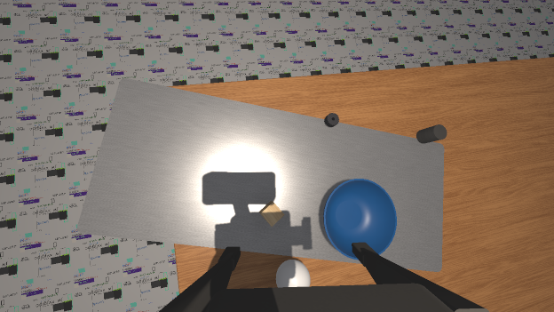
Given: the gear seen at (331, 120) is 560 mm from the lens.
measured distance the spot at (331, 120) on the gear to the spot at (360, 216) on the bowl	269 mm.
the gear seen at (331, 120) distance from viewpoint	560 mm.
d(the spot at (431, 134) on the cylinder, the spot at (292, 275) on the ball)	524 mm.
